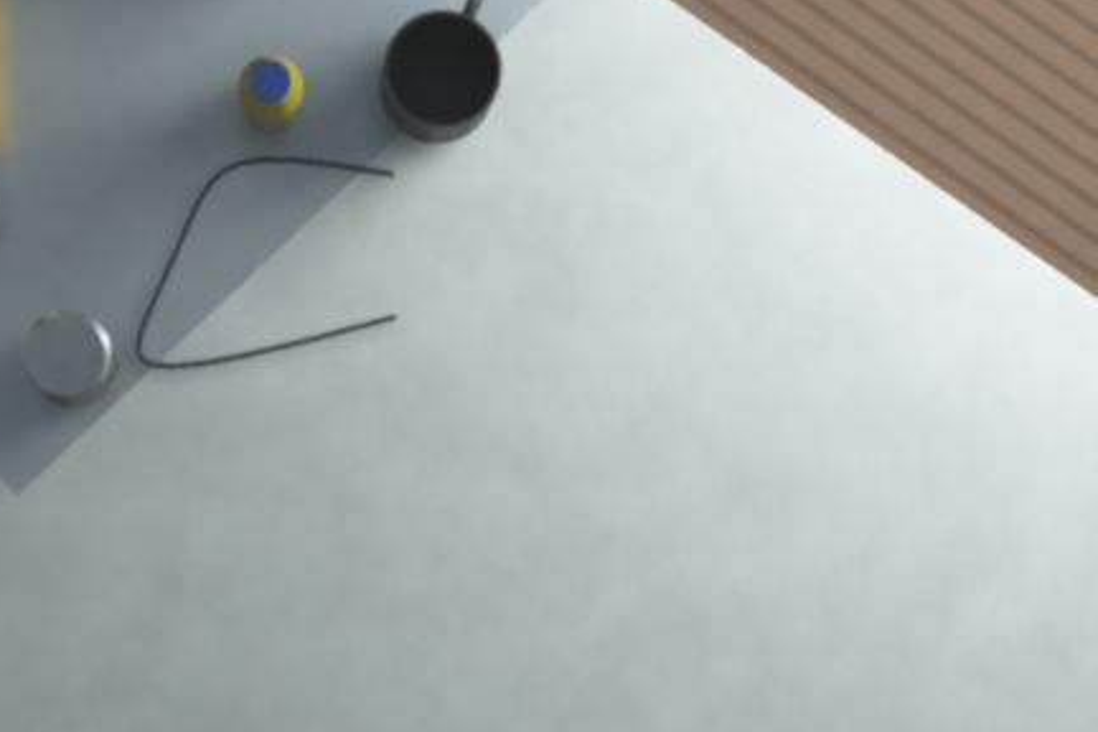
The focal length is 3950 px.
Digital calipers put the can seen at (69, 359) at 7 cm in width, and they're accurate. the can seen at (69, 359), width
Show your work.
Actual size = 7.0 cm (as stated)
There's nothing to calculate: the width is 7.0 cm.
